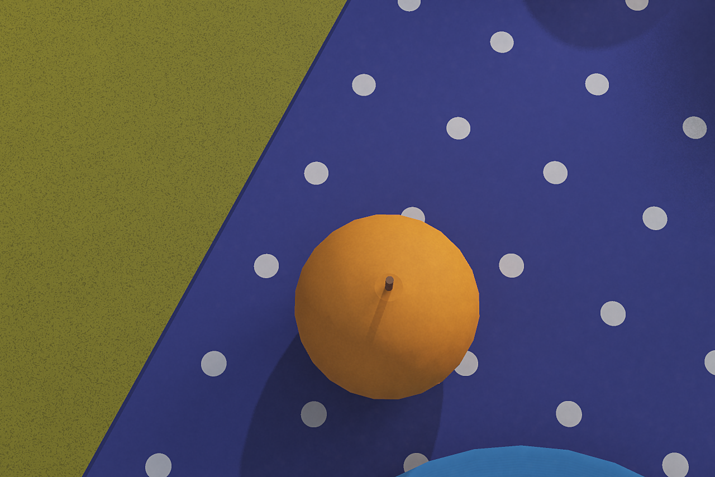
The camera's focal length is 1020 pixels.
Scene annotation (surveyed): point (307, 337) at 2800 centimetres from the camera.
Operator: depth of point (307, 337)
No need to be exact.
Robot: That 2800 centimetres doesn't fit this picture. I'd estimate 34 centimetres.
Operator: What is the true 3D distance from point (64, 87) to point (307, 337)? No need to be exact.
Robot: 110 centimetres
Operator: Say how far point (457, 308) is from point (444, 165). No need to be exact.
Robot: 8 centimetres
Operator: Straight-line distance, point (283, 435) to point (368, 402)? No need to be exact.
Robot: 3 centimetres
